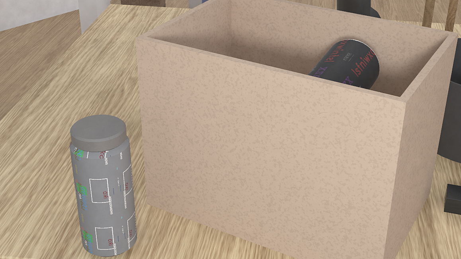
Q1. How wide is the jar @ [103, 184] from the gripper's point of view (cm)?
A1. 5.9cm

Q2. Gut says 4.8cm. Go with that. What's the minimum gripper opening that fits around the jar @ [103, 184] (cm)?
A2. 5.9cm

